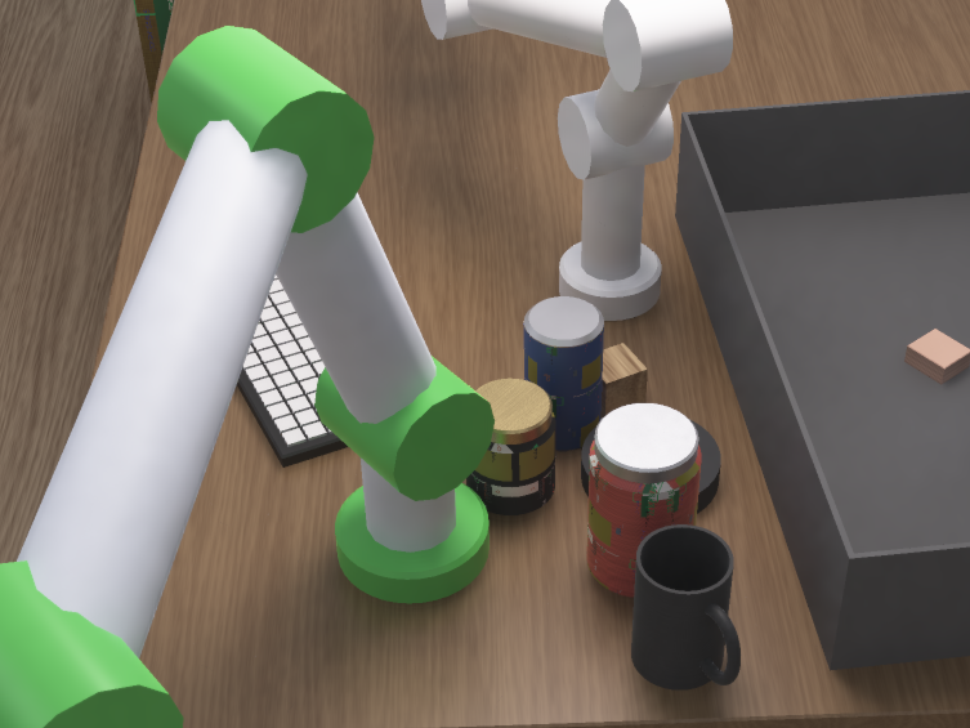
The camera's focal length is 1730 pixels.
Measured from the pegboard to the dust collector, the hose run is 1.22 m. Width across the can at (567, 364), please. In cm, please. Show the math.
Depth ≈ 143.4 cm
Edges: (524, 373), (602, 373)
Size in the image = 602 - 524 = 78 px
Physical size = depth × size in the image / focal length = 143.4 × 78 / 1730 = 6.5 cm
